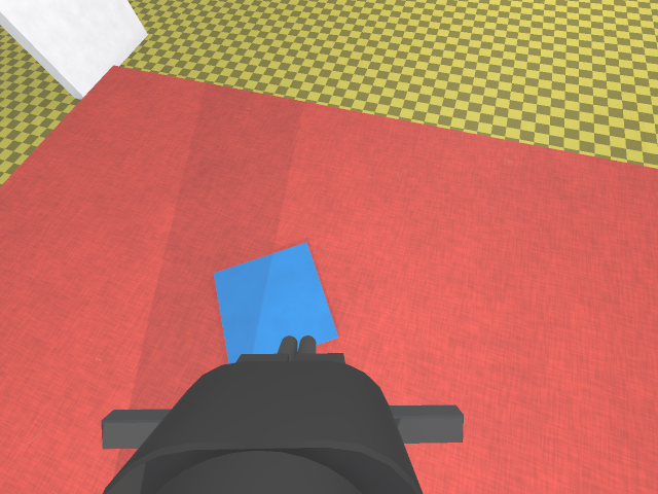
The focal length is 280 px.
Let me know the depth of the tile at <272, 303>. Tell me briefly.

Its depth is about 27.8 cm.

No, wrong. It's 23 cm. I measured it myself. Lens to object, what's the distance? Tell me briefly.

It's 23 cm away.

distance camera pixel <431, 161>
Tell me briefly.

The depth is 28.1 cm.

